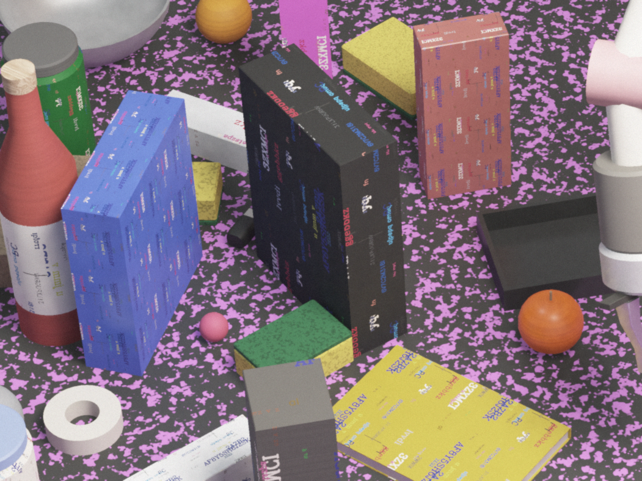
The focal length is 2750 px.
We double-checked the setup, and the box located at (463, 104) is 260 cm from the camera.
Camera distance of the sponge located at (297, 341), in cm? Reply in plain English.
The sponge located at (297, 341) has a depth from the camera of 248 centimetres.
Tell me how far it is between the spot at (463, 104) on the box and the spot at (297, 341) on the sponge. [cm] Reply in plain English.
Going straight from the spot at (463, 104) on the box to the spot at (297, 341) on the sponge covers 30 centimetres.
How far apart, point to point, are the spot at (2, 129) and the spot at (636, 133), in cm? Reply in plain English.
Going straight from the spot at (2, 129) to the spot at (636, 133) covers 84 centimetres.
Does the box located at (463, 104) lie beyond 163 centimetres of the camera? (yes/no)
Yes.
